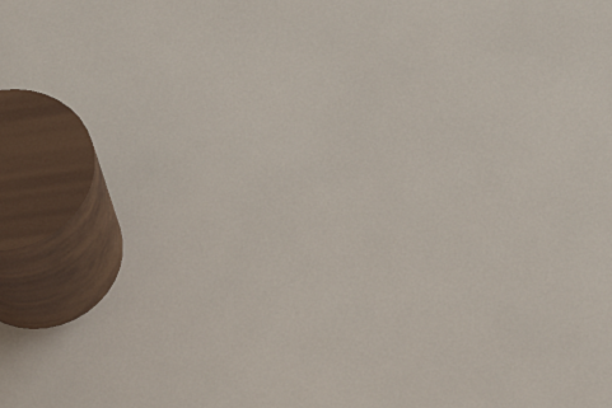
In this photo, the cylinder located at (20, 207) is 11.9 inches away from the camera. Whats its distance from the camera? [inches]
11.9 inches.
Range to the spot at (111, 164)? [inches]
13.7 inches.
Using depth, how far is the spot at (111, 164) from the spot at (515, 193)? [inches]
3.3 inches.
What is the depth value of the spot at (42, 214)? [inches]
11.9 inches.
